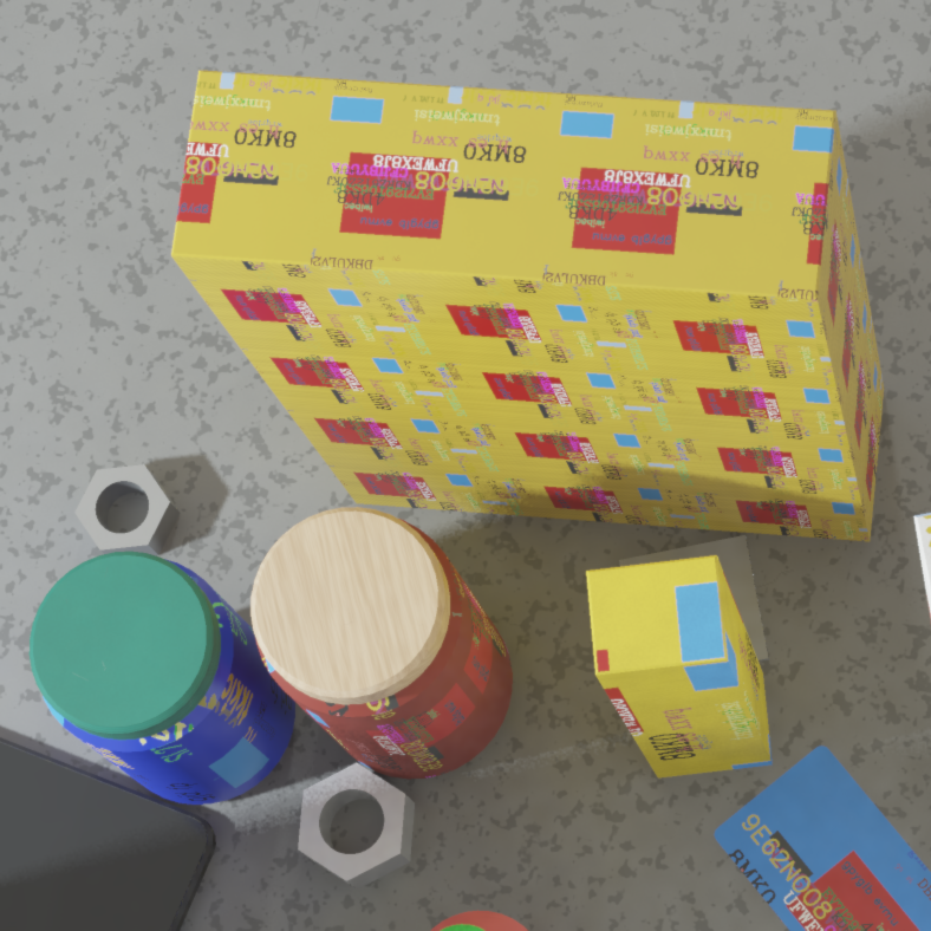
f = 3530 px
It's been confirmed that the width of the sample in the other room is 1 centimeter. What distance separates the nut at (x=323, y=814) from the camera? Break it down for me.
Real span ≈ 4.7 cm
Endpoints: (304, 791), (409, 860)
Span in pixels = sqrt((409 - 304)^2 + (860 - 791)^2) = 126 px
Depth = focal length * real span / span in pixels = 3530 * 4.7 / 126 = 131.7 cm
